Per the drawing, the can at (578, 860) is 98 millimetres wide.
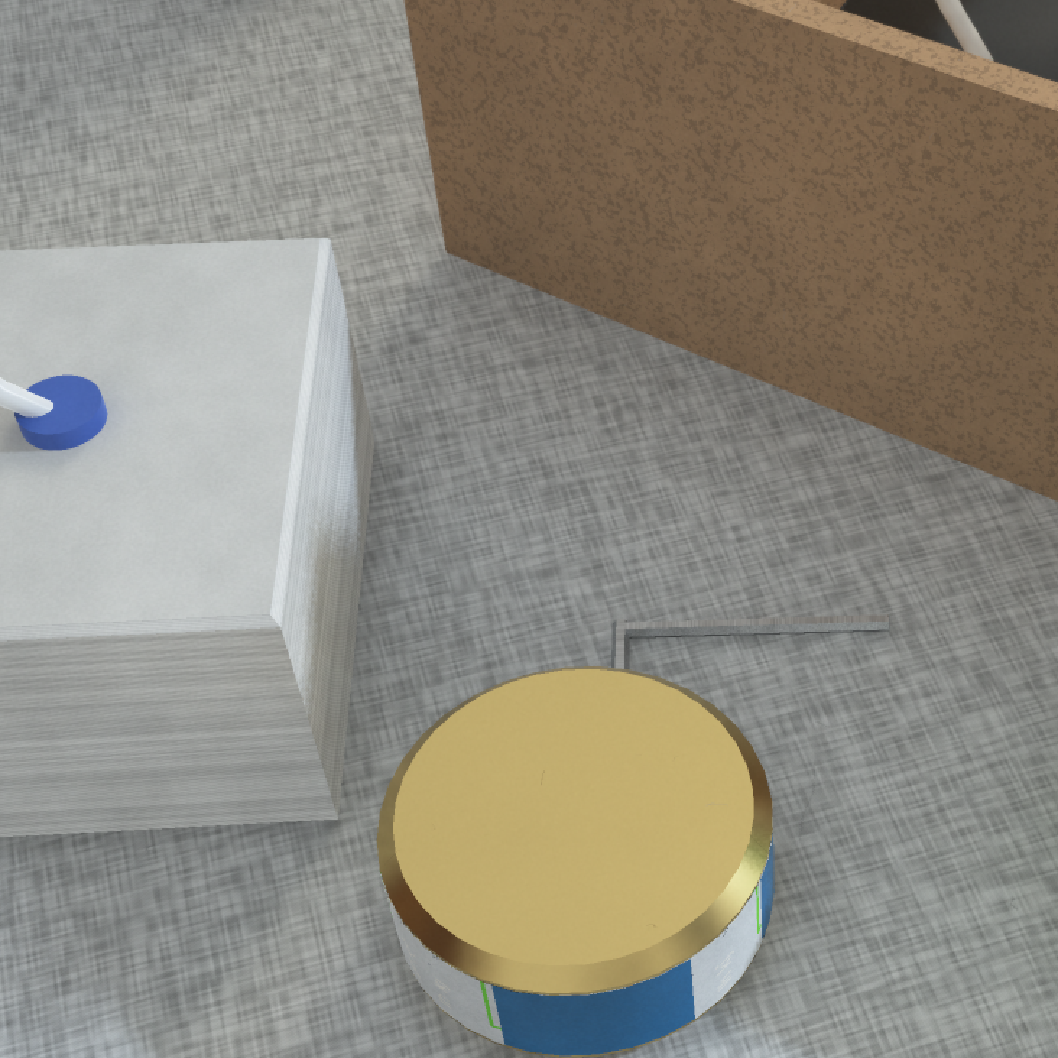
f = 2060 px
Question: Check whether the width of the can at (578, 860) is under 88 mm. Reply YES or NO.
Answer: NO

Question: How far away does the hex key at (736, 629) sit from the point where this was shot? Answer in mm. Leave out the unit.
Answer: 610

